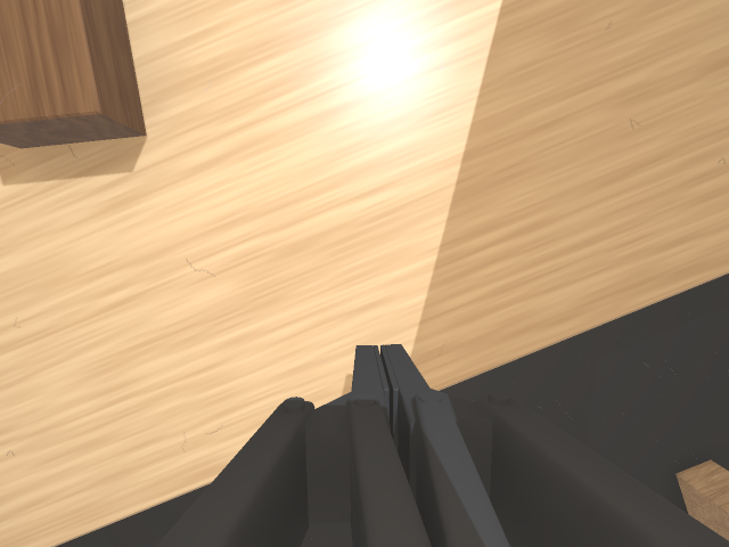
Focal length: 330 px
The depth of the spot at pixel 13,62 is 11 centimetres.
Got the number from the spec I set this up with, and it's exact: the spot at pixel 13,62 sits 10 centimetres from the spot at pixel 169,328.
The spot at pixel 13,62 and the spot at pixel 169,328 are 10 centimetres apart.
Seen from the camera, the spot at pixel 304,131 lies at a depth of 13 centimetres.
